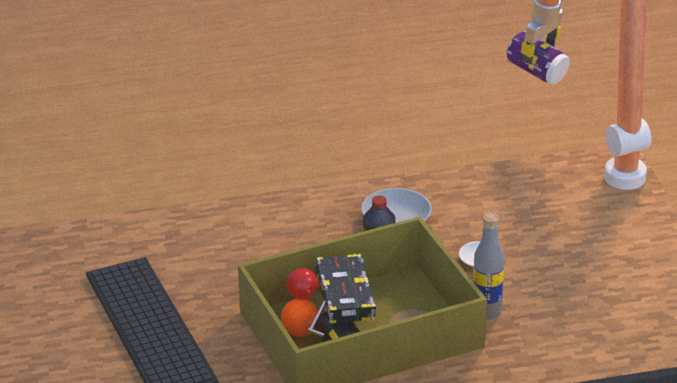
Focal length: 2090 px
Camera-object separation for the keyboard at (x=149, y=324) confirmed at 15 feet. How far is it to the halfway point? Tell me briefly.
It works out to 7.5 feet.
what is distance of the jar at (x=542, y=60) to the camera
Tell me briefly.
Depth: 17.4 feet.
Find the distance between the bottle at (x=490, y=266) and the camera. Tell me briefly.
That's 14.8 feet.
